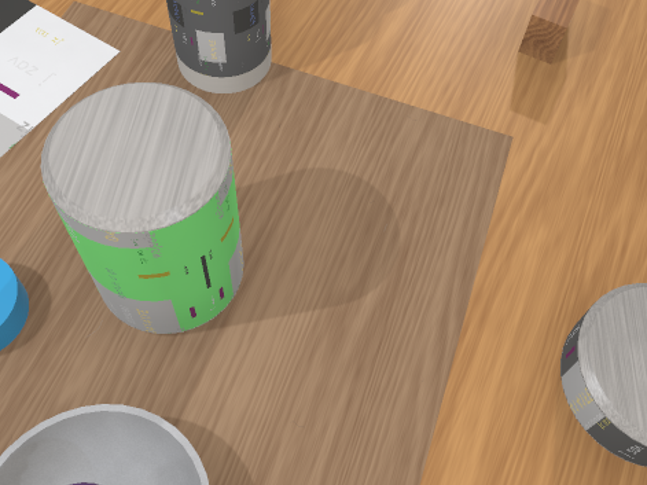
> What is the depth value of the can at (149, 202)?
approximately 280 mm
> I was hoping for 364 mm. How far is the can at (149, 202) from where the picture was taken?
approximately 280 mm
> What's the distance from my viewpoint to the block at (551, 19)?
approximately 447 mm
